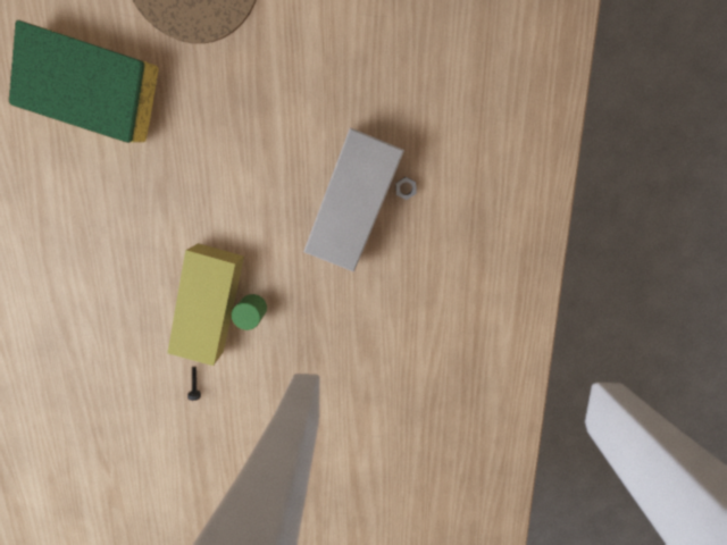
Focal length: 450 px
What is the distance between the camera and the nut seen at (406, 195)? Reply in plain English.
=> Roughly 37 cm from the viewpoint.
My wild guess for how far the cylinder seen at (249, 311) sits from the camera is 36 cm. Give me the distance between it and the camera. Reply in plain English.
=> Approximately 38.7 cm.
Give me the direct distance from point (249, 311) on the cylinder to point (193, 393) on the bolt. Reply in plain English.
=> Estimated: 11.3 cm.
